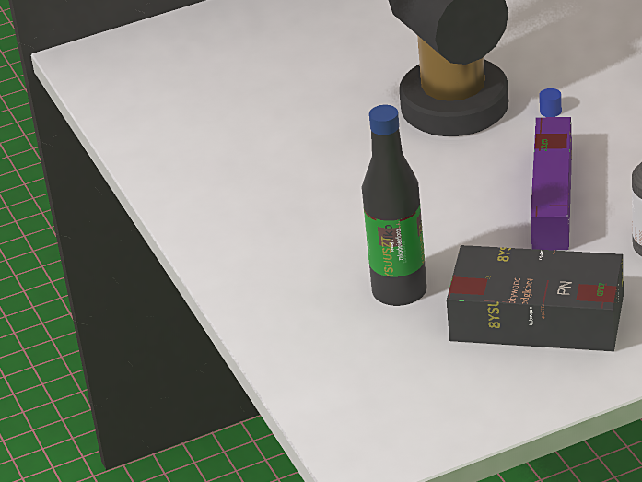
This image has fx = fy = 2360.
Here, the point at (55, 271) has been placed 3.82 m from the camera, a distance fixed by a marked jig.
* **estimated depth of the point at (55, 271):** 3.82 m
